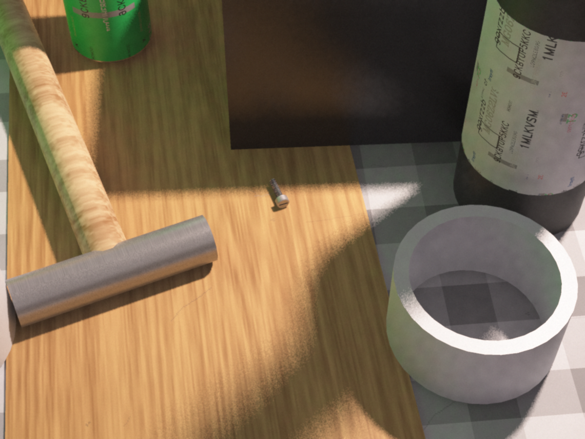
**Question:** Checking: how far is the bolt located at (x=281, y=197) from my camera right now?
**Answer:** About 0.61 m

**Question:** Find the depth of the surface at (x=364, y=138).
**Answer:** About 0.642 m

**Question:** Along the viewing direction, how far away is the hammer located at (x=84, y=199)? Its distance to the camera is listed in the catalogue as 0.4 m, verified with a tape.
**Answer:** 0.4 m

